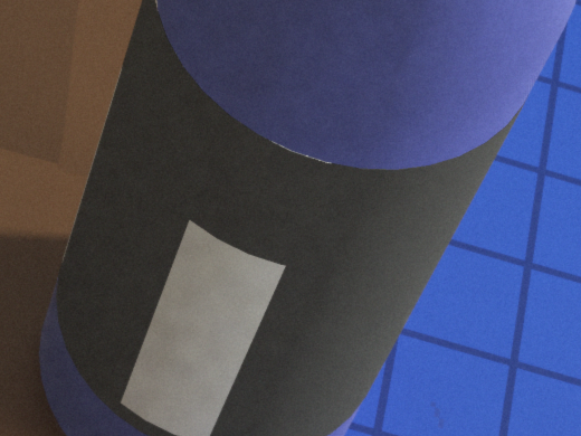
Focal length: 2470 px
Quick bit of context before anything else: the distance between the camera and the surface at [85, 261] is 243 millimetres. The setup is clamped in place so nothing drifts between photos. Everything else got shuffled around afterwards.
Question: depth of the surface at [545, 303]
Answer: 286 millimetres.

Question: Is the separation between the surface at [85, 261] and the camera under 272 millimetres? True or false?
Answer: True.

